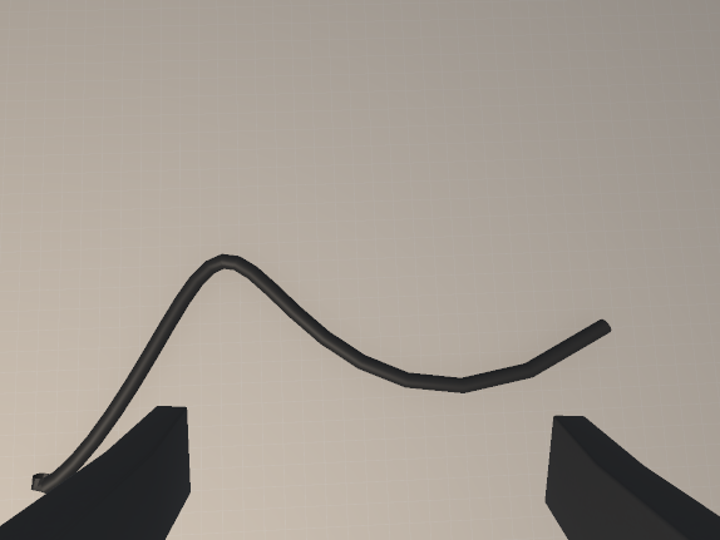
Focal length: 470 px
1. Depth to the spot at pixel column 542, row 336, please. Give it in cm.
22.1 centimetres
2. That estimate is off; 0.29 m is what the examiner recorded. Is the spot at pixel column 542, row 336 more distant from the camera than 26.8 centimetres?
yes
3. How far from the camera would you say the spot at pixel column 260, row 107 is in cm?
29.6 centimetres
